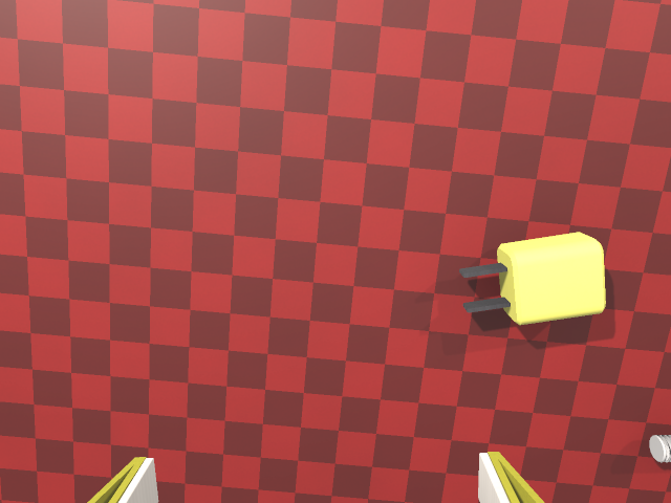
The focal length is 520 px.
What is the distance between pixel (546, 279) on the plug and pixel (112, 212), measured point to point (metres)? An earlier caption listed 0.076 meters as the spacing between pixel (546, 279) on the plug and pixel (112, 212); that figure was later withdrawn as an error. They're about 0.151 meters apart.
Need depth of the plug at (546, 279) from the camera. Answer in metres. Around 0.17 meters.
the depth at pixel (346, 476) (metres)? It's about 0.21 meters away.
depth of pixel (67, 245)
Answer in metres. 0.189 meters, roughly.
